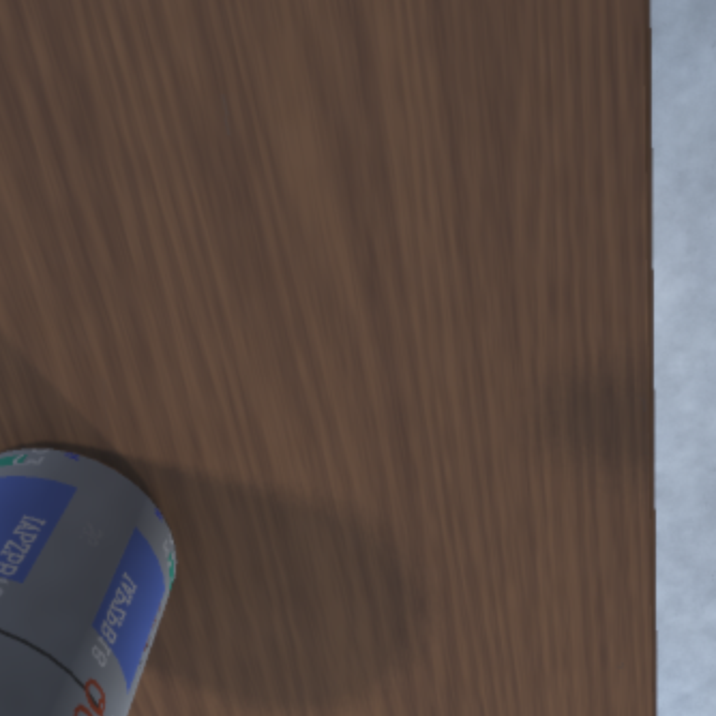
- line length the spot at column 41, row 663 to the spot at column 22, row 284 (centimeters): 9.5
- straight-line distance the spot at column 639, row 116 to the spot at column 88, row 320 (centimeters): 14
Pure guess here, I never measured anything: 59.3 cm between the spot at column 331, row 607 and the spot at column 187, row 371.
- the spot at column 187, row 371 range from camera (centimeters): 24
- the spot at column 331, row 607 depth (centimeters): 27
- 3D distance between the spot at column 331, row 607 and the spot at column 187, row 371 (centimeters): 8.5
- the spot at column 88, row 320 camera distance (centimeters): 23.6
